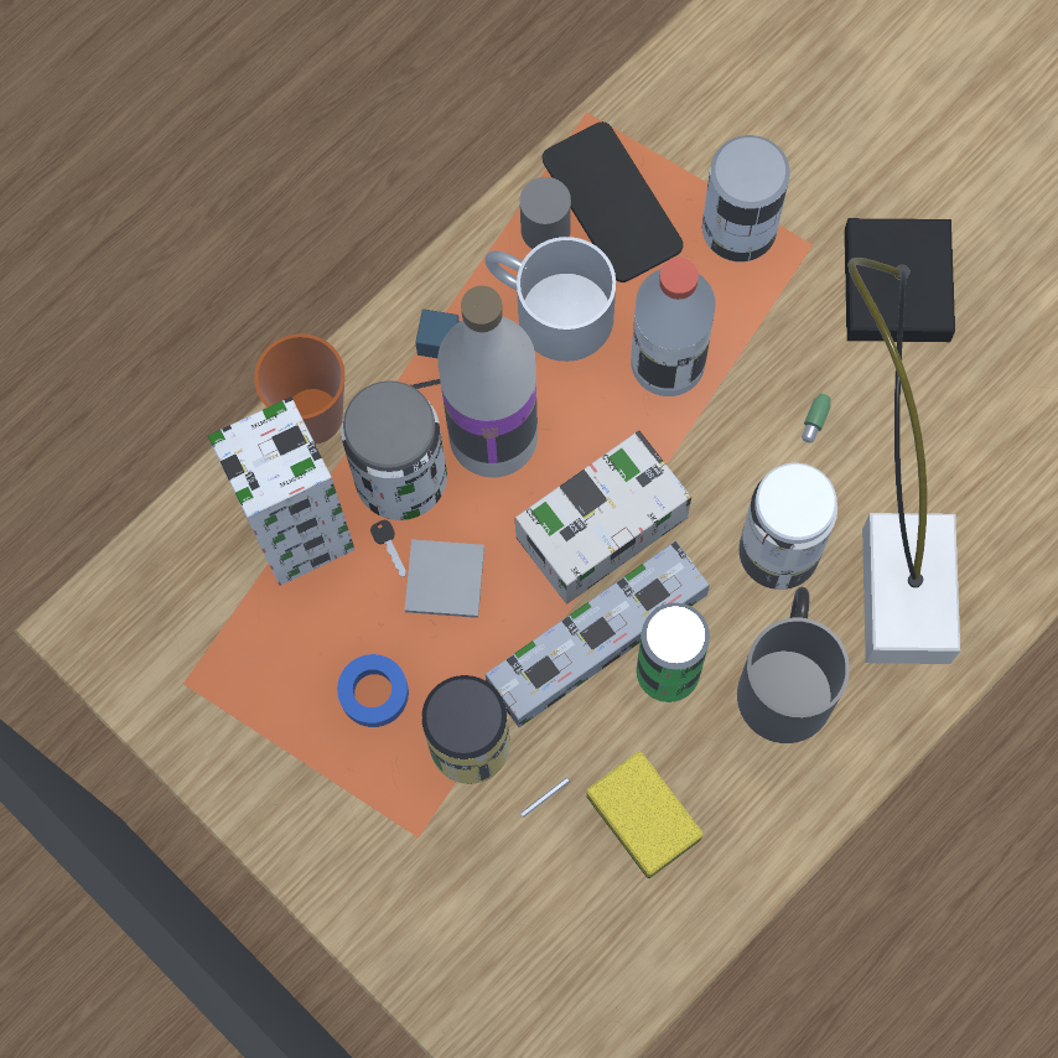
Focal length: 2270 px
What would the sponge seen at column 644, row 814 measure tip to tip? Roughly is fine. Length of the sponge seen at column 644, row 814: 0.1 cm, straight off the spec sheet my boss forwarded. Roughly 0.1 m. The 0.1 cm figure must have the wrong number or unit.
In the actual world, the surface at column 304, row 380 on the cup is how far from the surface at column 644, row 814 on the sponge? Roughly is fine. approx. 0.5 m
